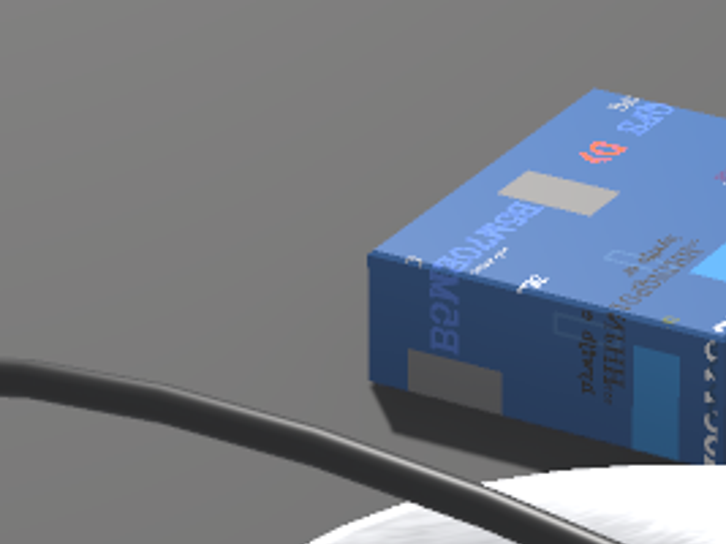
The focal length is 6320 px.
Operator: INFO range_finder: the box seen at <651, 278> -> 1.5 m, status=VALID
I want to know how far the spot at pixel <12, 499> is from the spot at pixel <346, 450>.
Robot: The straight-line distance between the spot at pixel <12, 499> and the spot at pixel <346, 450> is 0.389 m.
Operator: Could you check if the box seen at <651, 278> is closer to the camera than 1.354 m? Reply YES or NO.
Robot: NO
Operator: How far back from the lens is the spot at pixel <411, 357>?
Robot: The z-distance from the camera to the spot at pixel <411, 357> is 1.521 m.
